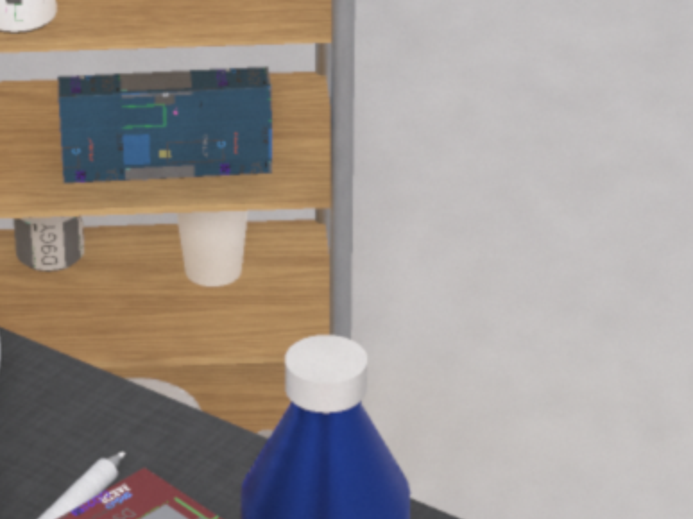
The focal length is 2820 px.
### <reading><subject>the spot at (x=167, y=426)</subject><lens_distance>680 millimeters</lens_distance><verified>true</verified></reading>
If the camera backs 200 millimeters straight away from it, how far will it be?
880 millimeters

